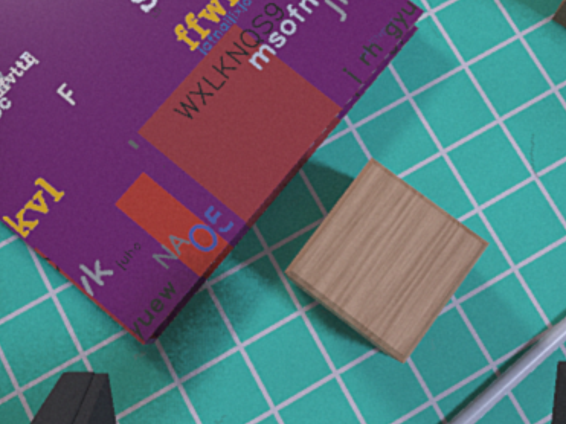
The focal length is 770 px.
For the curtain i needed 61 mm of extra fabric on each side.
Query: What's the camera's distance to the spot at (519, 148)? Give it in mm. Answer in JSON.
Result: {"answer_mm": 232}
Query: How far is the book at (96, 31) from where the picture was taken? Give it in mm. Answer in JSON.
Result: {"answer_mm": 228}
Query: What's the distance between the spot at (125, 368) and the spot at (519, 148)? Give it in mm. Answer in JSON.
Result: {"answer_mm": 135}
